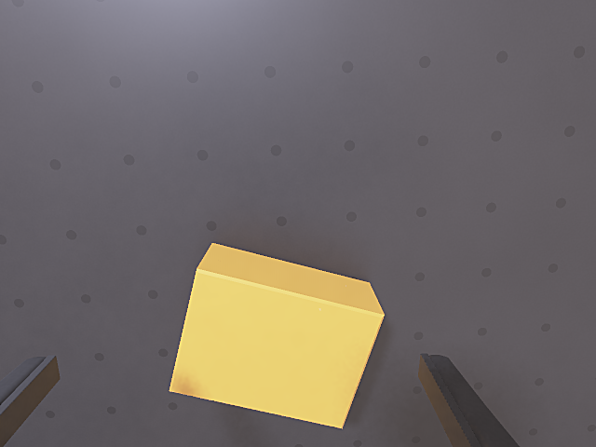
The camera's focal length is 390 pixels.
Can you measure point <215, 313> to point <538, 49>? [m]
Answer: 0.15
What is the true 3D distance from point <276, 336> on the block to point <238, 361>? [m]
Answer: 0.017
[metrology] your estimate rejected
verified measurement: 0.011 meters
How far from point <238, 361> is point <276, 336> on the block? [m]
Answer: 0.011
